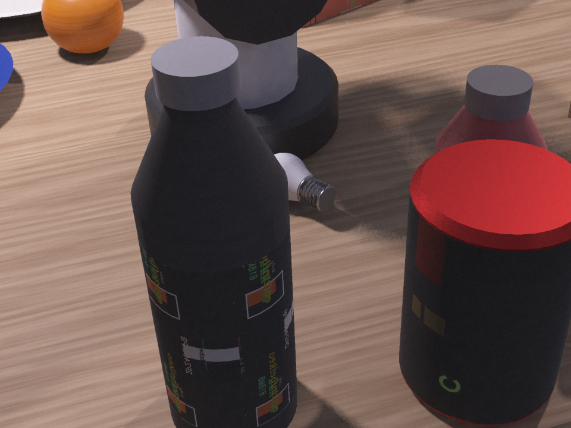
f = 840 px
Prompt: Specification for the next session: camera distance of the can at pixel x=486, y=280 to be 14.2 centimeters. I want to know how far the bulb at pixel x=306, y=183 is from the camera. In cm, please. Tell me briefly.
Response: Roughly 49.6 centimeters.

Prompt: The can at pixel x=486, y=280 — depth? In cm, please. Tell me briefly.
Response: Close to 32.3 centimeters.

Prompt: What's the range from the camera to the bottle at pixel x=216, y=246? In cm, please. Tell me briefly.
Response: Depth: 29.9 centimeters.

